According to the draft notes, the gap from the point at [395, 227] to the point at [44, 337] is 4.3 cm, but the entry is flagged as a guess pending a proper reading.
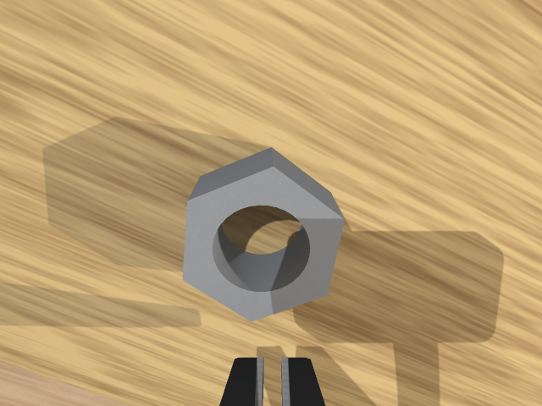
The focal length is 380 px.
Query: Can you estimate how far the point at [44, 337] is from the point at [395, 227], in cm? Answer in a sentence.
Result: I'd say 12.2 cm.
